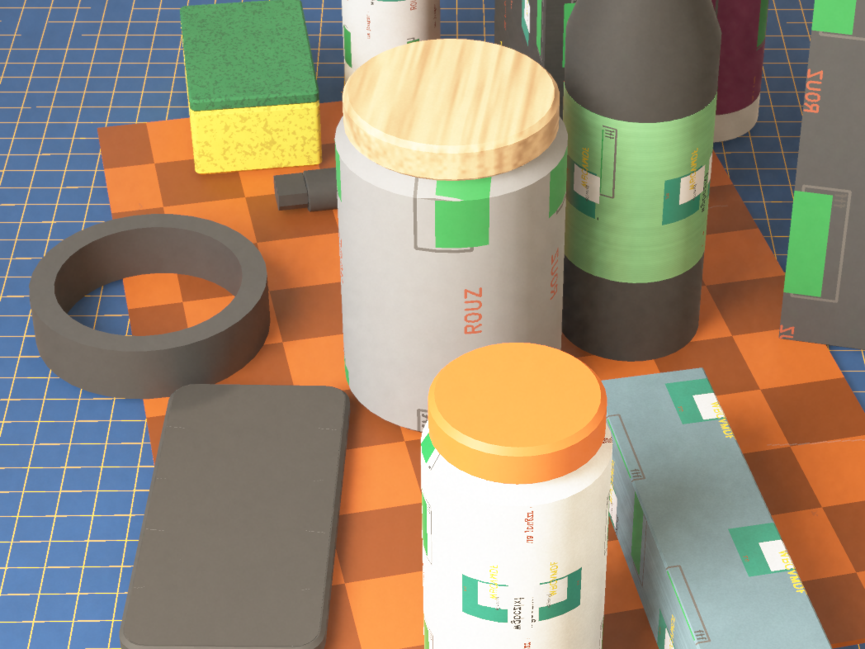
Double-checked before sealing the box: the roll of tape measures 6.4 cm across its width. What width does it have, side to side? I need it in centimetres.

6.4 cm.

